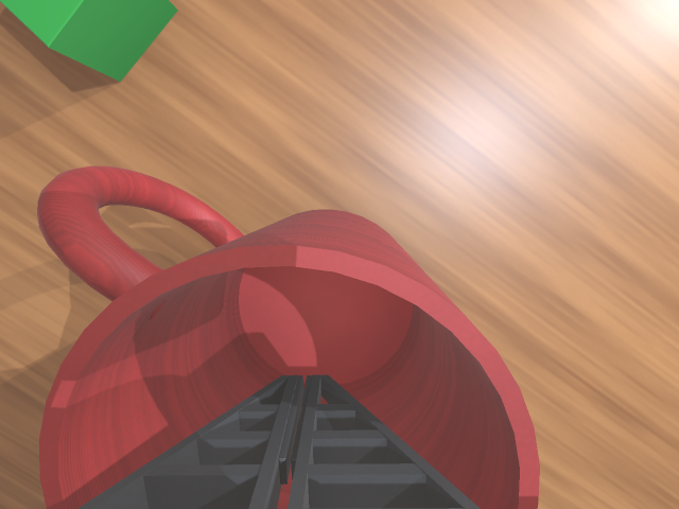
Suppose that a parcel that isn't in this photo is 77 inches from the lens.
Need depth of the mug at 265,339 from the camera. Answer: 6 inches
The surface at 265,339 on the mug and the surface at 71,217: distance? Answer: 3.9 inches
